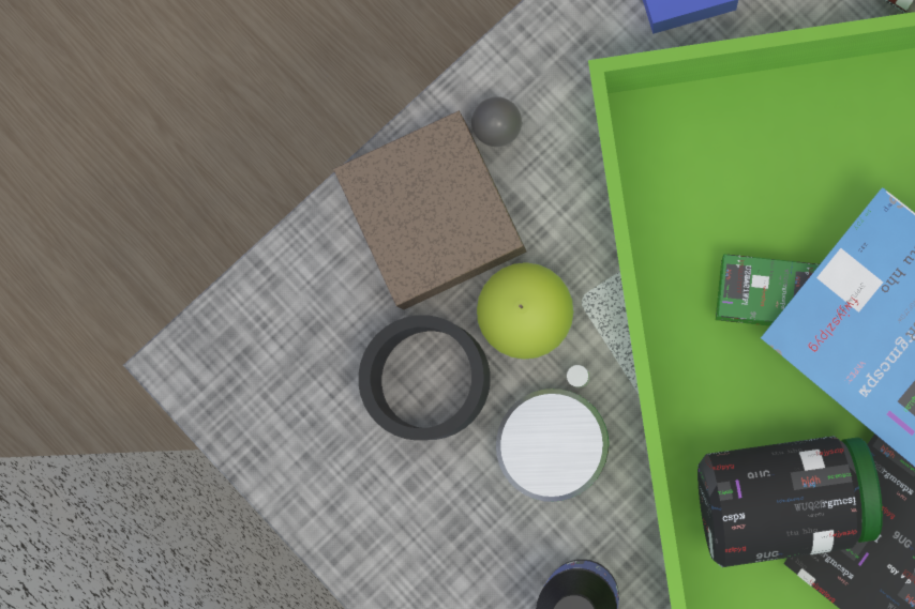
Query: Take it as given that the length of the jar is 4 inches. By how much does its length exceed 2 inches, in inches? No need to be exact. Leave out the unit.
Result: 2
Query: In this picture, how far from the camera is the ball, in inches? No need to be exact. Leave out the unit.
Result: 35
